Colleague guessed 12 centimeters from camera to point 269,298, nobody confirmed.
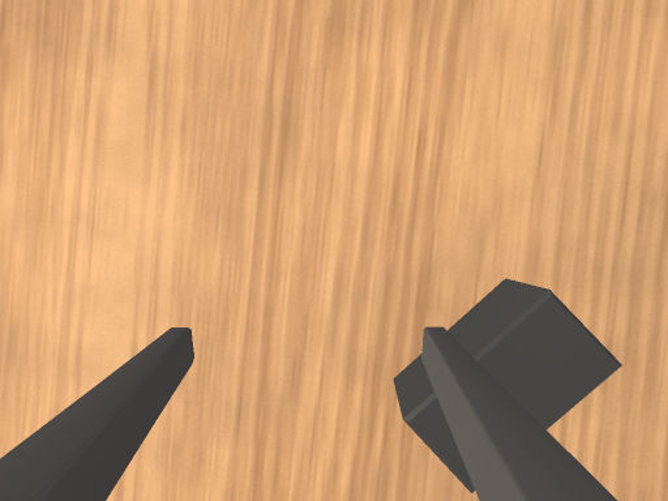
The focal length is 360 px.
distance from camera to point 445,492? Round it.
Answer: approx. 14 centimeters
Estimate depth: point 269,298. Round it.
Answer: approx. 15 centimeters
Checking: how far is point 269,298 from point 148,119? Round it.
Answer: approx. 9 centimeters
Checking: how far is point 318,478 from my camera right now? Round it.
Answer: approx. 15 centimeters
